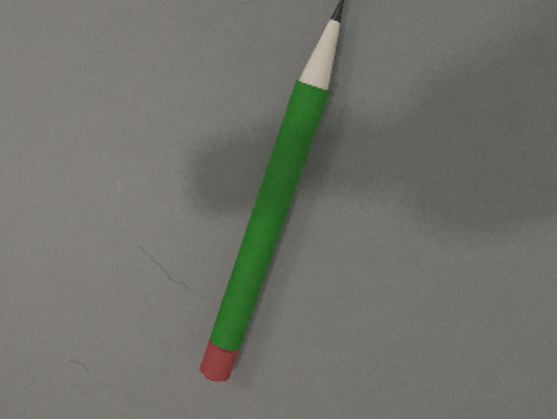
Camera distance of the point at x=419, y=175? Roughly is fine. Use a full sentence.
The range from the camera to the point at x=419, y=175 is 9 in.
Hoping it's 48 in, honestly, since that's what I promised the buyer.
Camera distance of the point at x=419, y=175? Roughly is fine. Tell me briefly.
The scene depth at the point at x=419, y=175 is 9 in.
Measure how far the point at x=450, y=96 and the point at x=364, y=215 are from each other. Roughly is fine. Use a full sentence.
The 3D distance between the point at x=450, y=96 and the point at x=364, y=215 comes to 2 in.
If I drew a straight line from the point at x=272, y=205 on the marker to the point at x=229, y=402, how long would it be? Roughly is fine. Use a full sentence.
A straight line from the point at x=272, y=205 on the marker to the point at x=229, y=402 would be 3 in long.
